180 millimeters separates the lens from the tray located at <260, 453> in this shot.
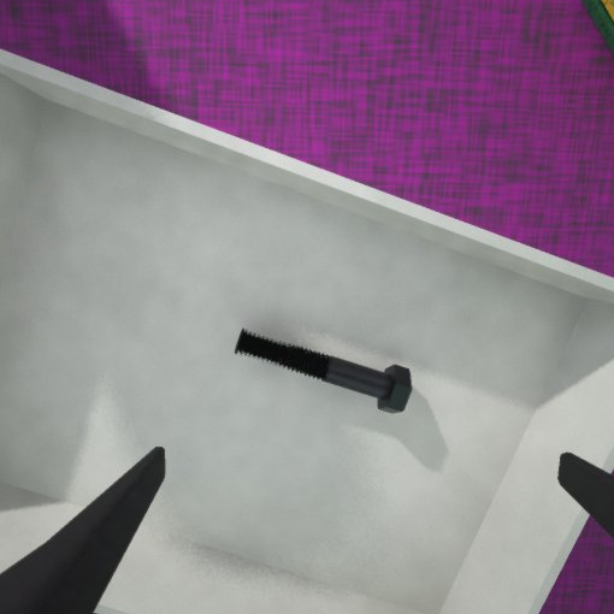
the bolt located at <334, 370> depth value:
159 millimeters.
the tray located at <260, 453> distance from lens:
180 millimeters.
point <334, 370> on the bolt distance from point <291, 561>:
106 millimeters.
